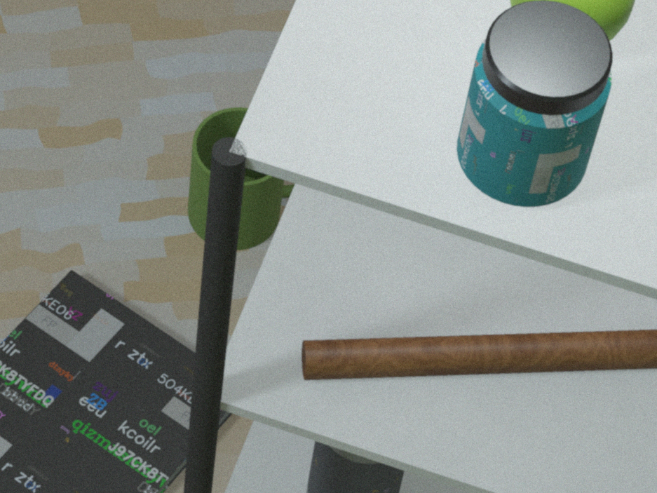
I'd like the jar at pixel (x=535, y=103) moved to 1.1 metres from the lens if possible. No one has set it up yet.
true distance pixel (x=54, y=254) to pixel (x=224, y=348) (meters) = 0.46
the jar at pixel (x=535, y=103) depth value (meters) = 1.22
